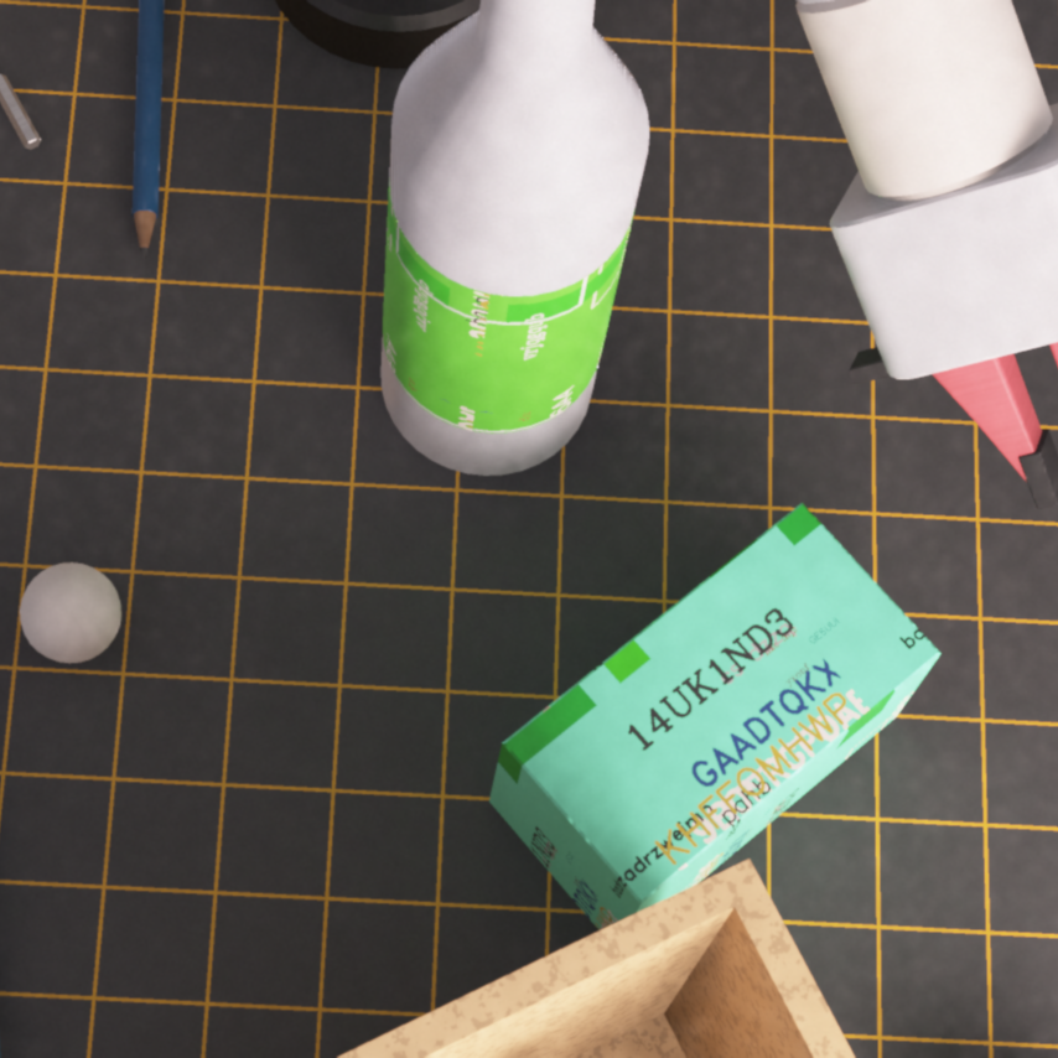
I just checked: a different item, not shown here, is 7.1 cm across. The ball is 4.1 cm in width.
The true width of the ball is 4.1 cm.
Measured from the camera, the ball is 110.6 cm away.
